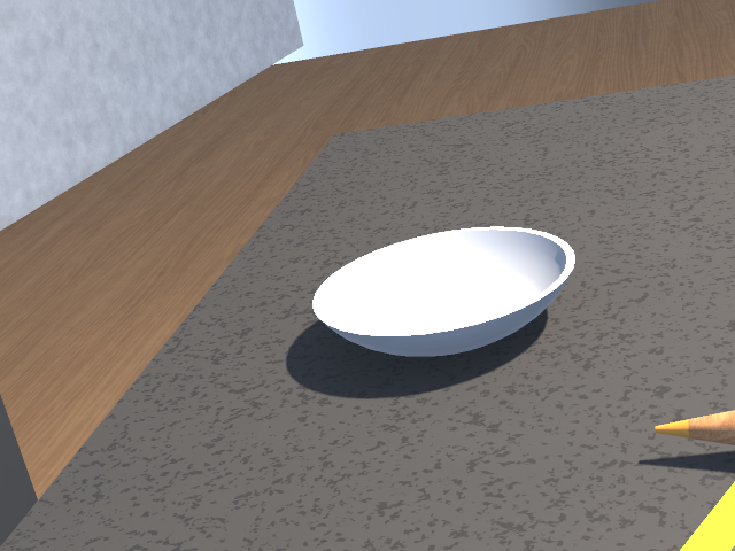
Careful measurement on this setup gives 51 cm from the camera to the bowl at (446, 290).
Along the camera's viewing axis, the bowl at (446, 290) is 51 cm out.
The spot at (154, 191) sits 410.3 cm from the camera.
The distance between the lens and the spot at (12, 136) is 411.4 cm.
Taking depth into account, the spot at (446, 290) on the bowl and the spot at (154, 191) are 368.2 cm apart.
